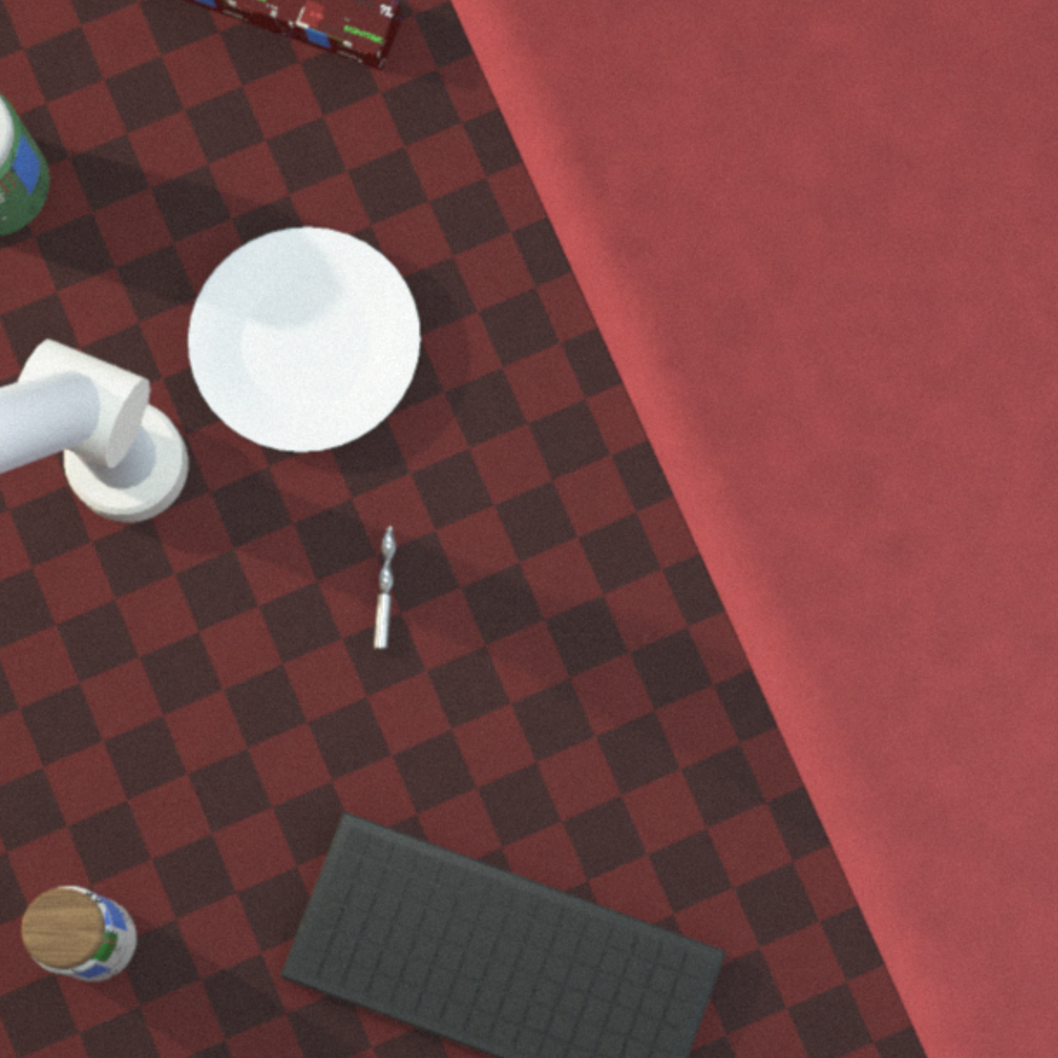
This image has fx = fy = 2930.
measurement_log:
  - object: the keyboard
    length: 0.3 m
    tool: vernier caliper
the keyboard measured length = 0.3 m
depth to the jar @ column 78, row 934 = 2.04 m
